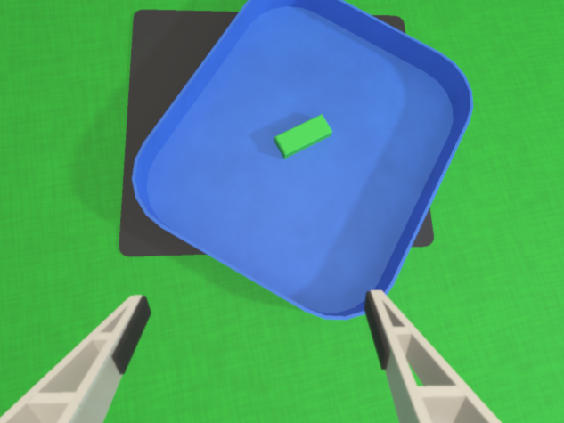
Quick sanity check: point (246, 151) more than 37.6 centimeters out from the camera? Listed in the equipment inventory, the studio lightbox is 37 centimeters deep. no
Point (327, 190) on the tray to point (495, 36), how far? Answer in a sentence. A string stretched from point (327, 190) on the tray to point (495, 36) would measure 28.9 centimeters.
